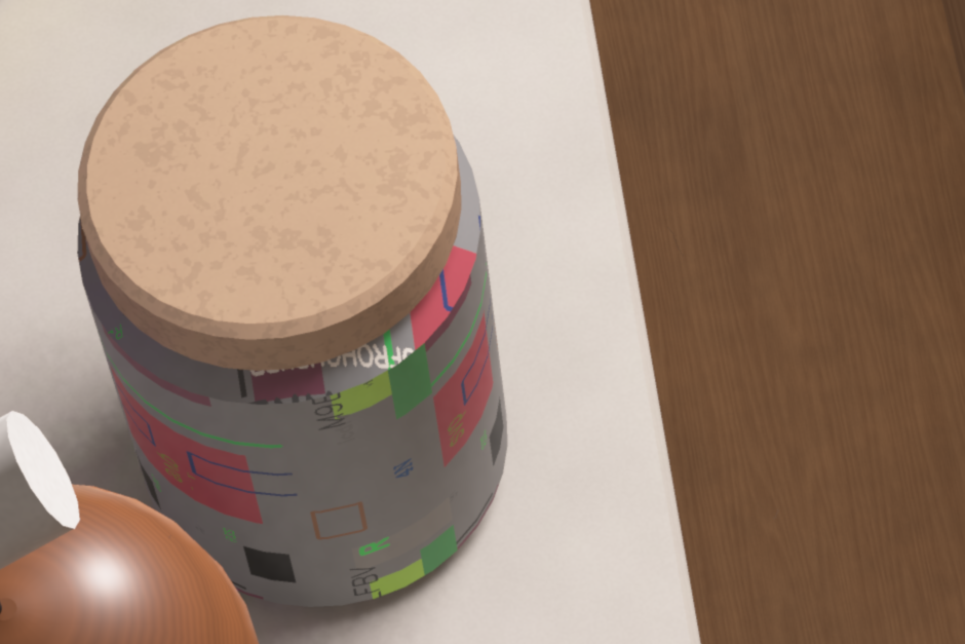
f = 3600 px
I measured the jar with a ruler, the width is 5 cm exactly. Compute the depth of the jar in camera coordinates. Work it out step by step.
Actual size: about 5.0 cm (given)
Edges: (104, 349), (487, 272)
Size in the image = sqrt((487 - 104)^2 + (349 - 272)^2) = 391 px
Depth = focal length * actual size / size in the image = 3600 * 5.0 / 391 = 46.0 cm
